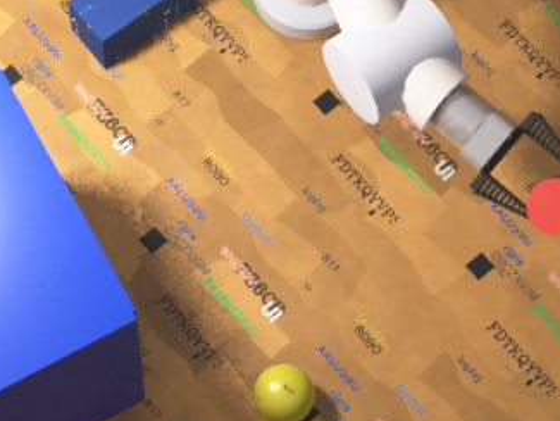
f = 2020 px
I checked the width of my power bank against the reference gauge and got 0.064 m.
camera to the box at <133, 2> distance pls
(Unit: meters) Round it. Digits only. 2.2
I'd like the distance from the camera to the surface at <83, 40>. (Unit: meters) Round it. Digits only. 2.2
